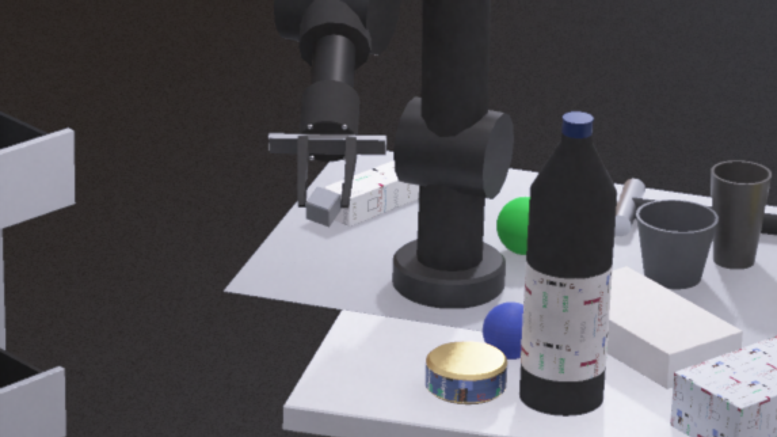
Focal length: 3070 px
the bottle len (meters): 0.32
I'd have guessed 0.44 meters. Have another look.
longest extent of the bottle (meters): 0.32
